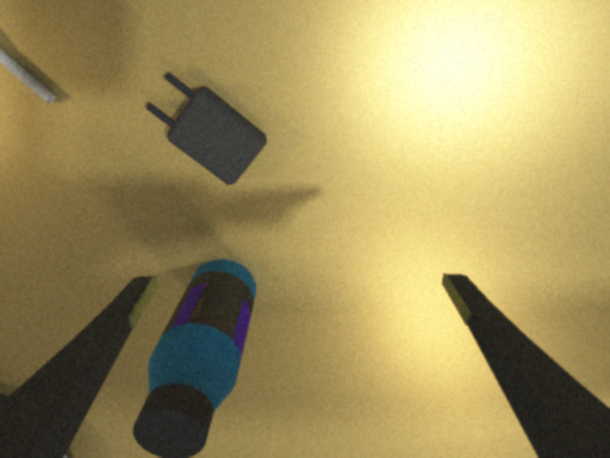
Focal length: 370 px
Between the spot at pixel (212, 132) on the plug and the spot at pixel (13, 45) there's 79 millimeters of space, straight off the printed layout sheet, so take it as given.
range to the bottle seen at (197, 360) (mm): 120
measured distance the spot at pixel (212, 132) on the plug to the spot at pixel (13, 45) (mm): 79
